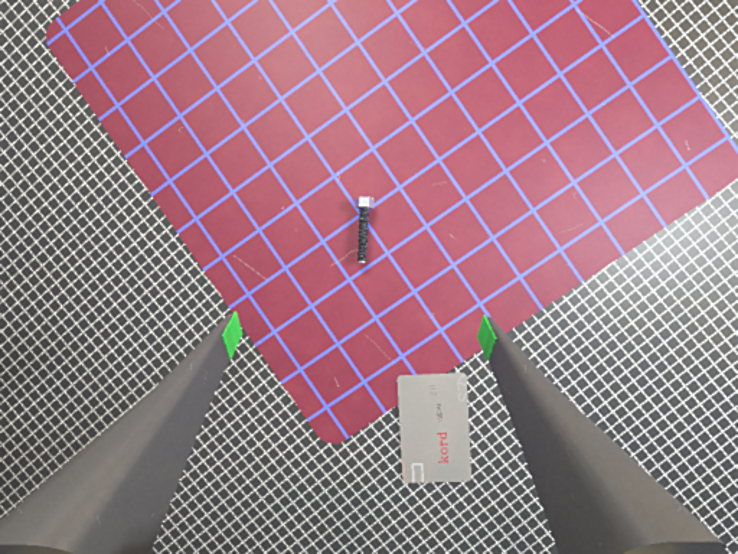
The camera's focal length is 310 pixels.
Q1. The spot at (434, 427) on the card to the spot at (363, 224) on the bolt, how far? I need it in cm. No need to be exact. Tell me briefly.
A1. That's roughly 17 cm.

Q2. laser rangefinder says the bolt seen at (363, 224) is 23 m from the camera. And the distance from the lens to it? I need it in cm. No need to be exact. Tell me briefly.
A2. Roughly 23 cm. The 23 m figure must have the wrong number or unit.

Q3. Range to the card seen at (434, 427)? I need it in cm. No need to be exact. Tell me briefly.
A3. Close to 24 cm.

